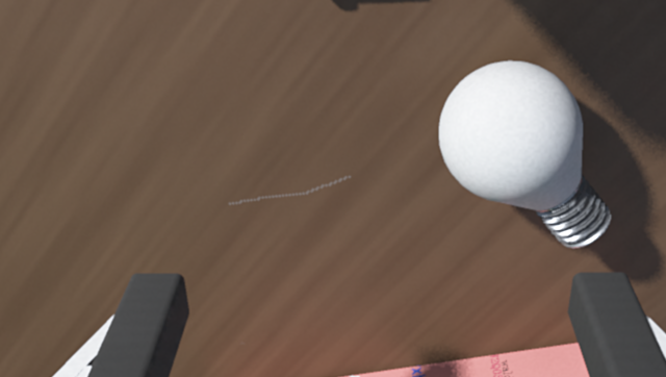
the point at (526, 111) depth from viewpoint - 14 centimeters.
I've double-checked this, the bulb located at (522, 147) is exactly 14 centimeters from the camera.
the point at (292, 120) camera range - 17 centimeters.
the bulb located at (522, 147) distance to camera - 14 centimeters.
